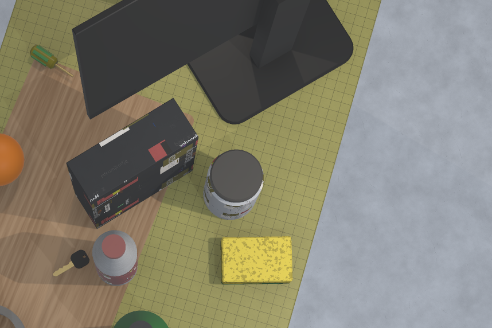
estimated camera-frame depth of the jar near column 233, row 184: 1.63 meters
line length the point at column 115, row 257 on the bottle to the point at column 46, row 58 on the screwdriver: 0.36 meters
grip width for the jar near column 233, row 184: 0.07 meters
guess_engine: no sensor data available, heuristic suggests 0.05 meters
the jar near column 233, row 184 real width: 0.07 meters
